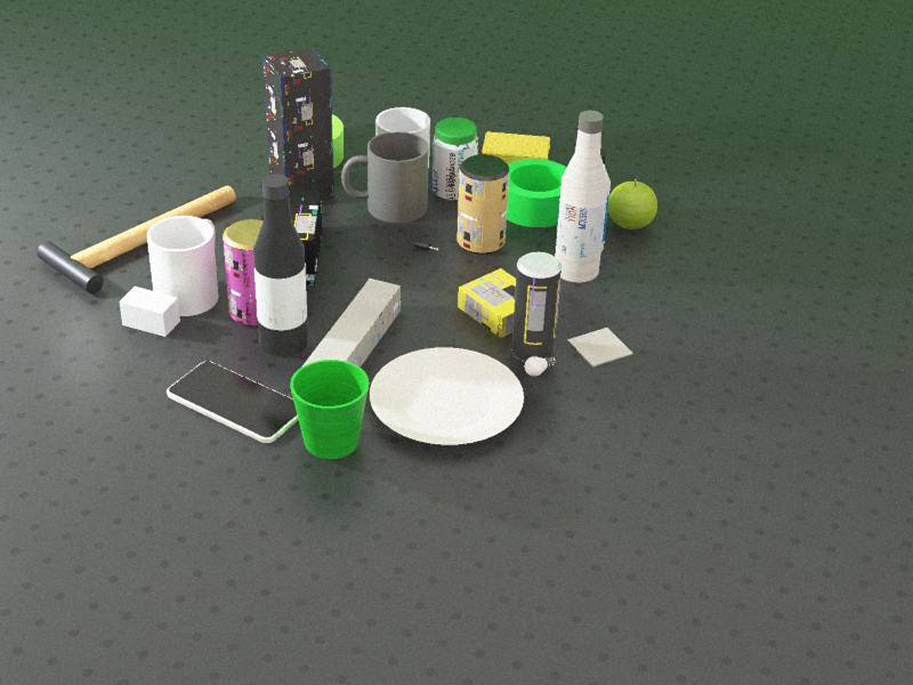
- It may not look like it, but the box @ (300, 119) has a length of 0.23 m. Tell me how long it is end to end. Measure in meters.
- 0.23 m, going by the figure you gave.
